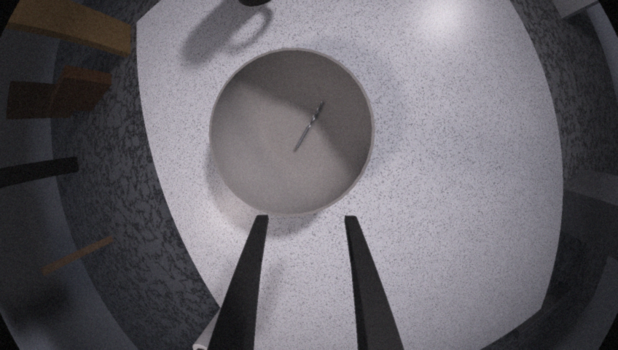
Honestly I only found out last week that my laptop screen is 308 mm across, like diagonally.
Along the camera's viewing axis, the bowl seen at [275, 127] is 248 mm out.
